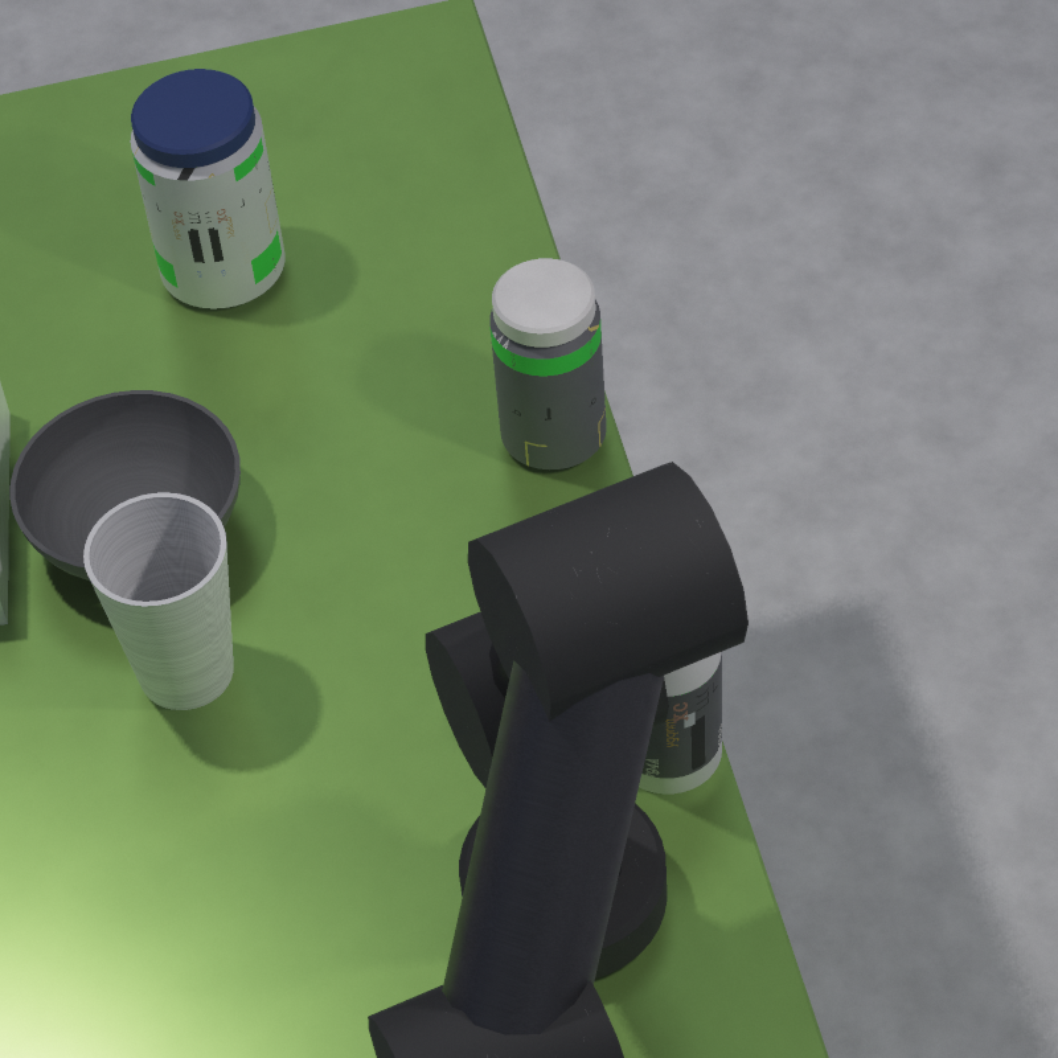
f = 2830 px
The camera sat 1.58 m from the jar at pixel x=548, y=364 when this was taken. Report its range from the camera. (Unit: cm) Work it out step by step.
Distance from the camera = 158.0 cm, as given
Answer: 158.0 cm
